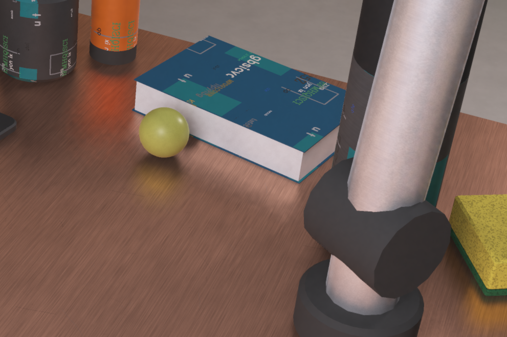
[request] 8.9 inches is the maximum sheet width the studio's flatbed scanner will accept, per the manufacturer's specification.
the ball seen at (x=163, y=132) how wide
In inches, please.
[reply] Around 1.7 inches across.
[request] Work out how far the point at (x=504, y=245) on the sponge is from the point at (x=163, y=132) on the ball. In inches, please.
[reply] Roughly 11.6 inches.
